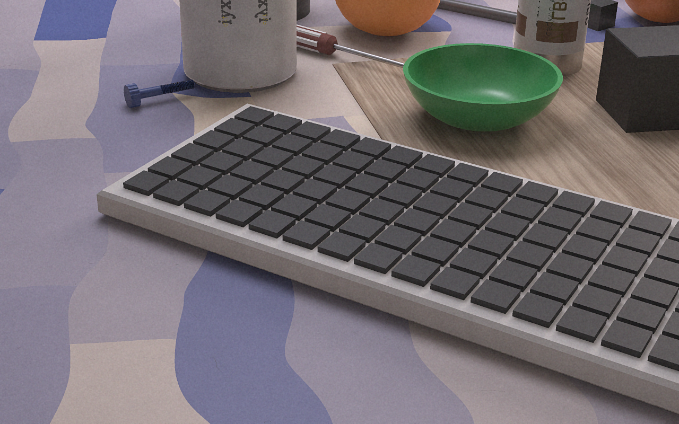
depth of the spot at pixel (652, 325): 43.8 cm
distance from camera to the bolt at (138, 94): 65.1 cm
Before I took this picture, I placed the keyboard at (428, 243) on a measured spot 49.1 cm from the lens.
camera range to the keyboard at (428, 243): 49.1 cm
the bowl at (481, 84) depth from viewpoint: 67.6 cm
